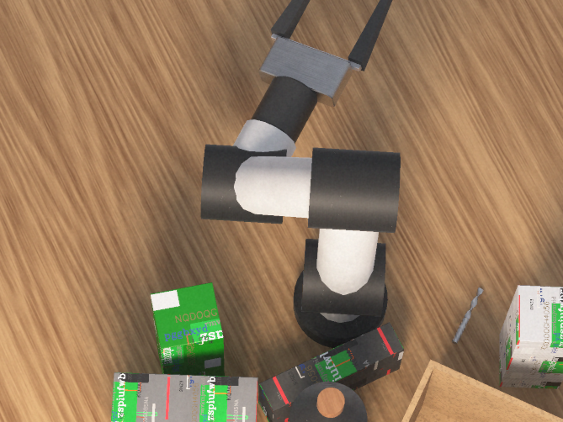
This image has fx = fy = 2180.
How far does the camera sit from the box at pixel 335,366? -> Close to 263 cm.
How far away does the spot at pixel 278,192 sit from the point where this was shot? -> About 248 cm from the camera.
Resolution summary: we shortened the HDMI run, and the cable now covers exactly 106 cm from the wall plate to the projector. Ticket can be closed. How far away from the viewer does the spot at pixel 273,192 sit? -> I'd say 249 cm.
